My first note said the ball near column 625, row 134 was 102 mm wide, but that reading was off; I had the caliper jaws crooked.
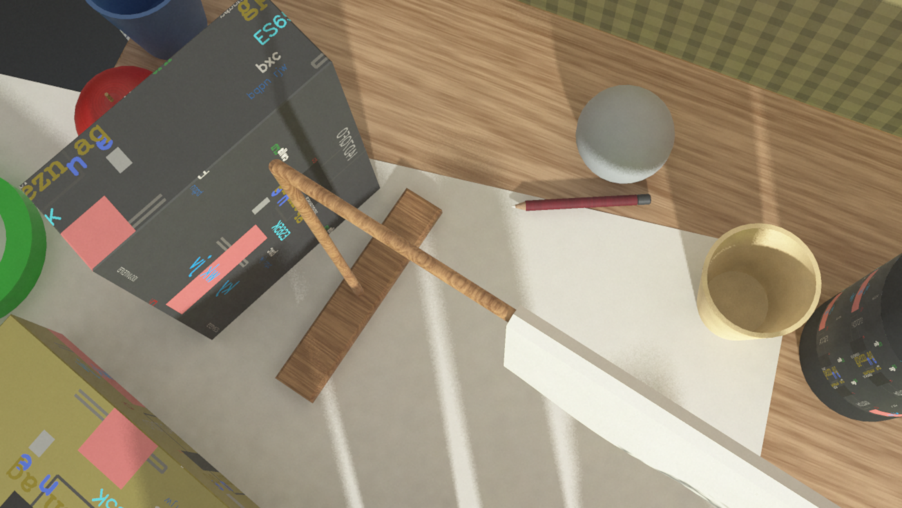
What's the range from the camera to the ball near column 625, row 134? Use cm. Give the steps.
True span ≈ 6.4 cm
Edge pixels: (581, 156), (669, 111)
Apparent span = sqrt((669 - 581)^2 + (156 - 111)^2) = 99 px
Focal length ≈ 1030 px
Distance = focal length * true span / apparent span = 1030 * 6.4 / 99 = 66.6 cm
